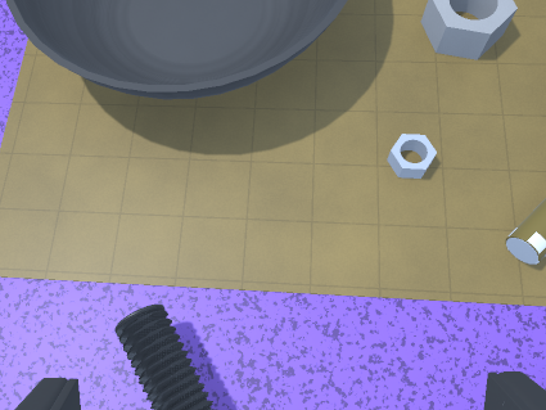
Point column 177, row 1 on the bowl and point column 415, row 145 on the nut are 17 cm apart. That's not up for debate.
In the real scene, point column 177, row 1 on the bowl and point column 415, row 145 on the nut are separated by 17 cm, point to point.
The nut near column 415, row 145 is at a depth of 30 cm.
